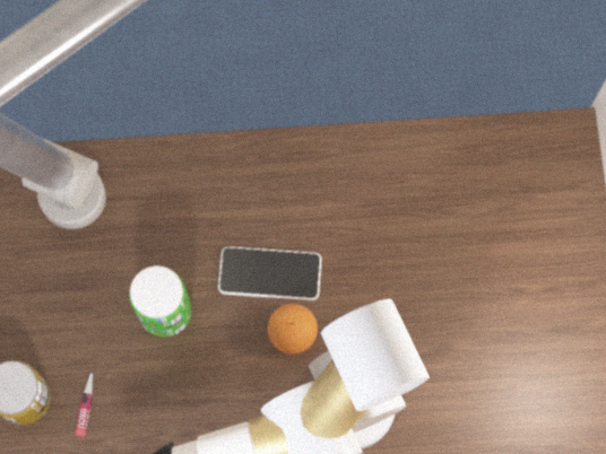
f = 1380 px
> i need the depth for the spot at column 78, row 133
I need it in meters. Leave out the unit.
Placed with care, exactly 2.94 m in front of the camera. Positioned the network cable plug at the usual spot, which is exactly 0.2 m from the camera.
2.94
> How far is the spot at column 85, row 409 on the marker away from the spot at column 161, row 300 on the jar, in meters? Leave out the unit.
0.21
